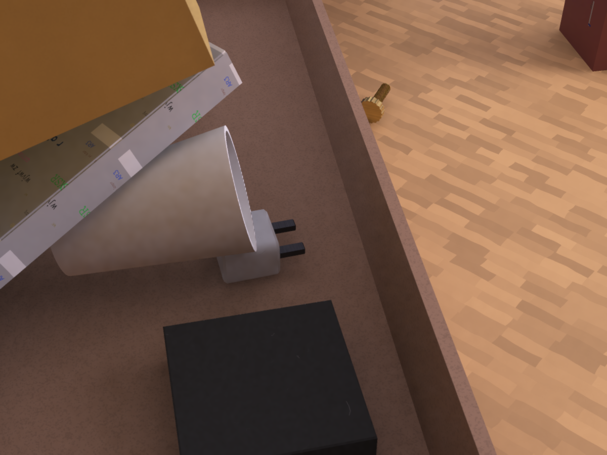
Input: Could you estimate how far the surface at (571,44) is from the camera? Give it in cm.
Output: about 74.2 centimeters
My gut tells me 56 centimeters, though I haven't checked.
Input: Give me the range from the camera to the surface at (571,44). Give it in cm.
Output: about 74.2 centimeters
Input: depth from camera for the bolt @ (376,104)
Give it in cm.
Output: about 64.7 centimeters
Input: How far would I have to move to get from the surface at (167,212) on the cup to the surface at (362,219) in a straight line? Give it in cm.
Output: about 13.3 centimeters
